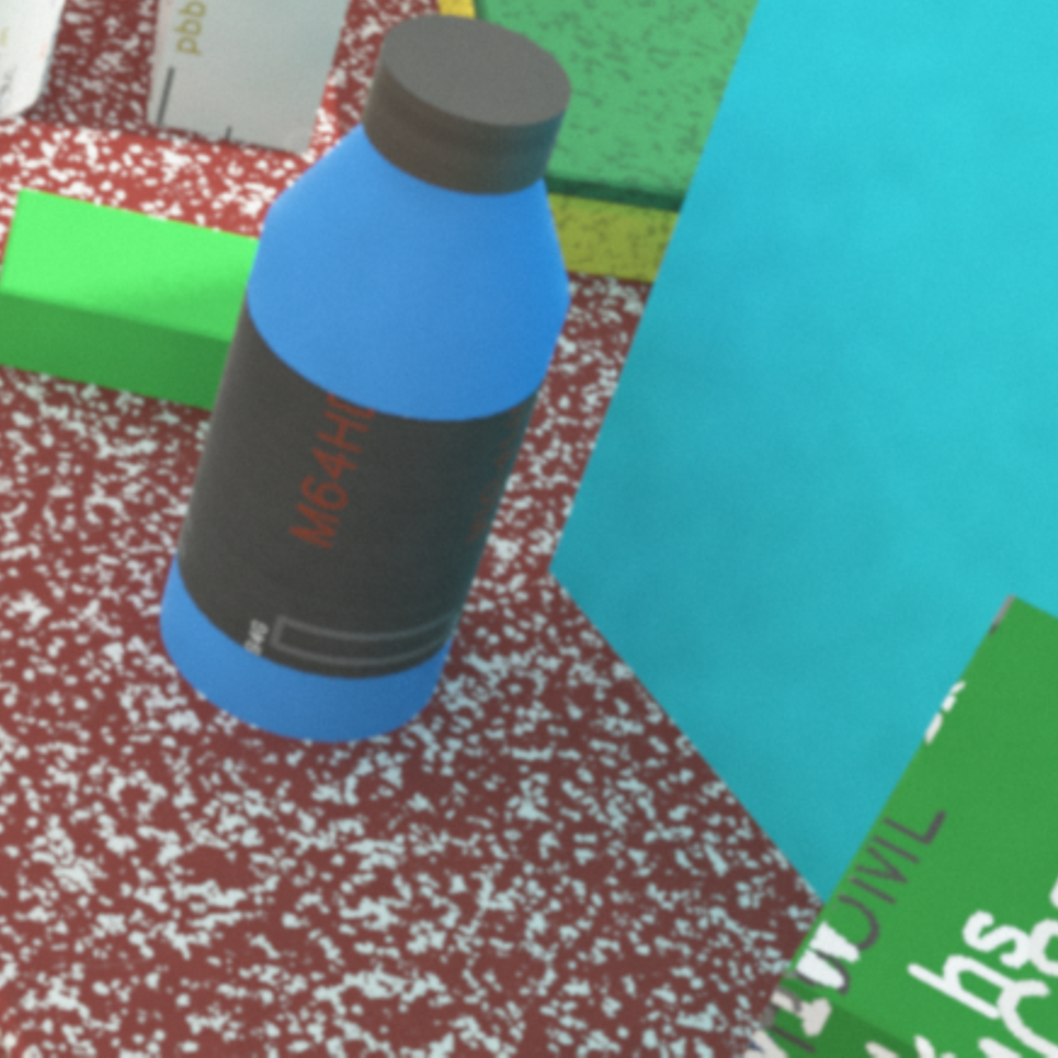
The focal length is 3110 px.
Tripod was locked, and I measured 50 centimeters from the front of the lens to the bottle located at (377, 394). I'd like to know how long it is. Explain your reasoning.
Depth ~ 50.0 cm (as stated)
Endpoints: (262, 726), (496, 24)
Span in pixels = sqrt((496 - 262)**2 + (726 - 24)**2) = 740 px
Real span = depth * span in pixels / focal length = 50.0 * 740 / 3110 = 11.9 cm
